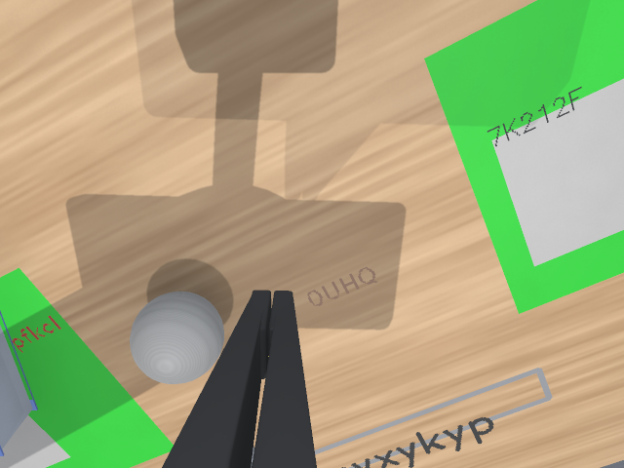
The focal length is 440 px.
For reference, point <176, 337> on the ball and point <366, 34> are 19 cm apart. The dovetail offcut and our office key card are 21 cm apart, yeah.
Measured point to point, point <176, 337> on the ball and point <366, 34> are 19 cm apart.
